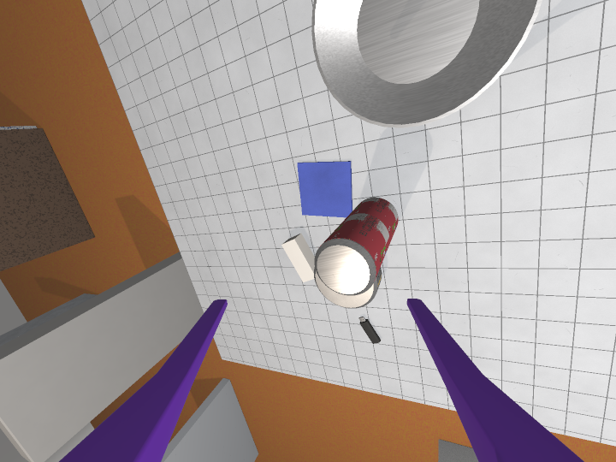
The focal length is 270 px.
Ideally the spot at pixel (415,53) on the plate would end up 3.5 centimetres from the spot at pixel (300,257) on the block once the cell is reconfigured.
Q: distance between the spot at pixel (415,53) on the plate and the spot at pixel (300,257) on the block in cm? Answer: 26.1
